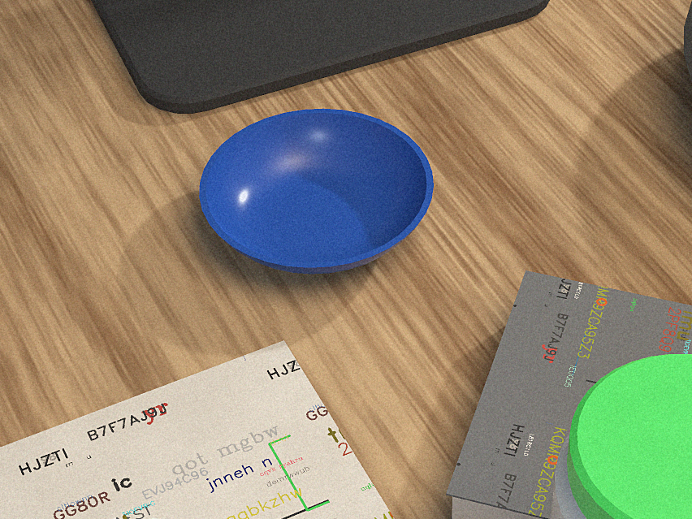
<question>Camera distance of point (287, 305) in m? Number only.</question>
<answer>0.686</answer>
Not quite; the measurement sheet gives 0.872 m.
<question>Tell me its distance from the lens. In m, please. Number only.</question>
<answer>0.872</answer>
